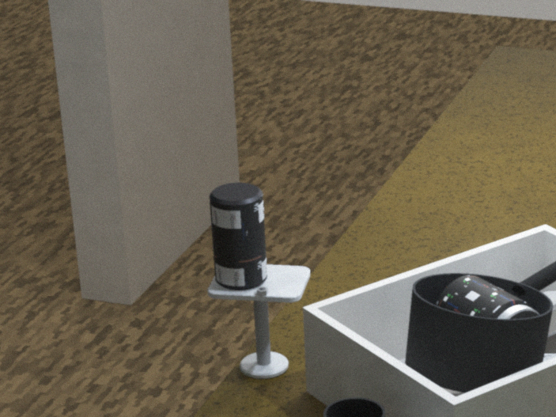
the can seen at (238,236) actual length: 0.13 m
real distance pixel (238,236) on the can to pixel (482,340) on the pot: 0.34 m
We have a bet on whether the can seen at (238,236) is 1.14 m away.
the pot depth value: 1.87 m
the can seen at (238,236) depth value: 1.99 m
